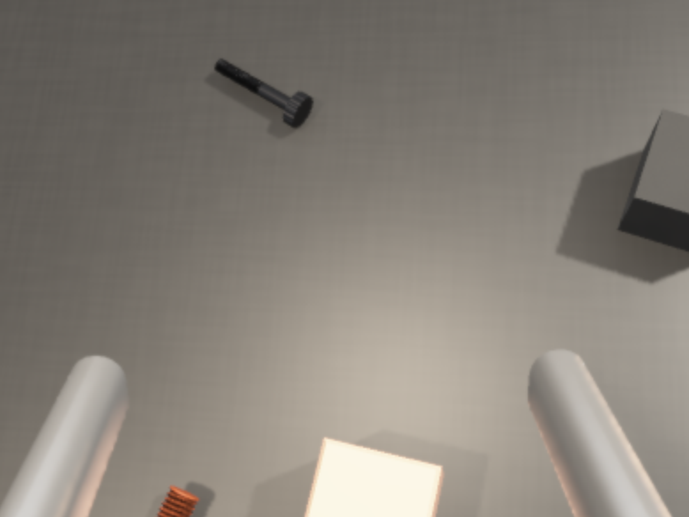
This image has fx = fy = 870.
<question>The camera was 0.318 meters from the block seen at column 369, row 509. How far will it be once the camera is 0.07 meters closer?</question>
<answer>0.248 meters.</answer>
